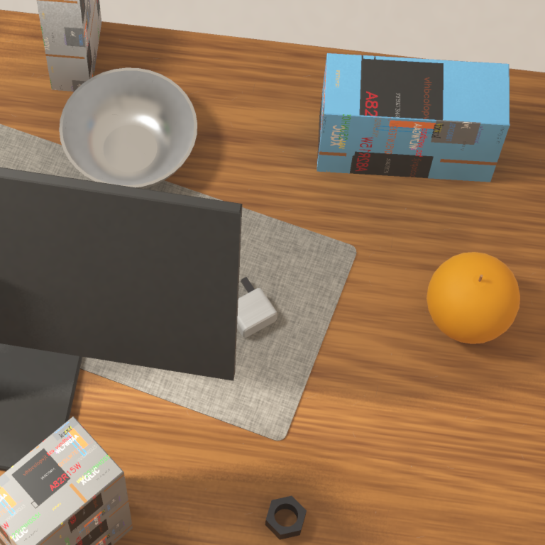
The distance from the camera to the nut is 1.42 metres.
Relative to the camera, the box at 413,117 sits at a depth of 1.47 metres.
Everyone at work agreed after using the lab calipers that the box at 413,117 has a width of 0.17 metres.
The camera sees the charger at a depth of 1.48 metres.
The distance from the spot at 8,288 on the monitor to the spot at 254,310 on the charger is 0.3 metres.
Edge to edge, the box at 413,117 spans 0.17 metres.
